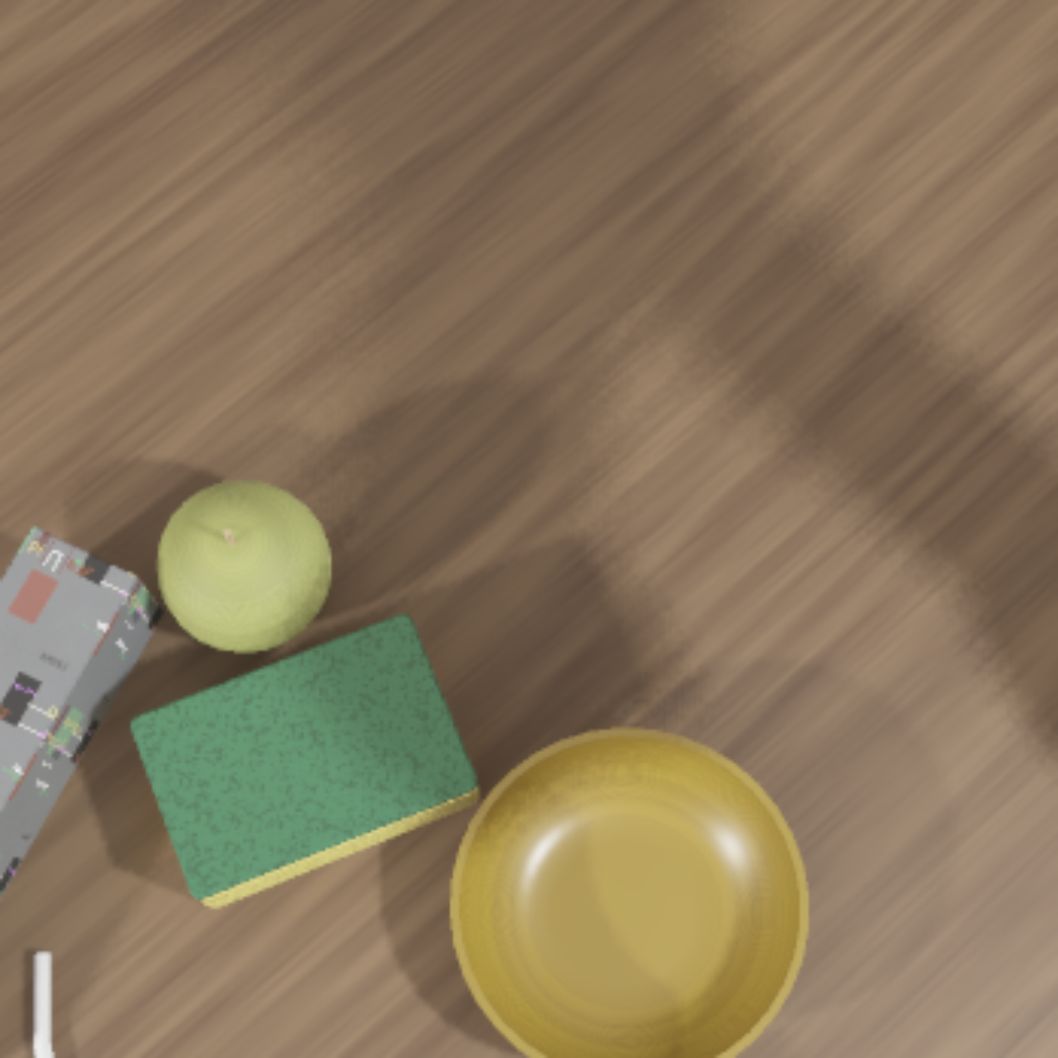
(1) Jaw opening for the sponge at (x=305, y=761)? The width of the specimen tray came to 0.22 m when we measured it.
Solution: 0.07 m.
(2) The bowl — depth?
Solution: 0.587 m.
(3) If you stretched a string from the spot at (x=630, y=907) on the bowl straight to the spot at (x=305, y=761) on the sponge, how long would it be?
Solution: 0.125 m.
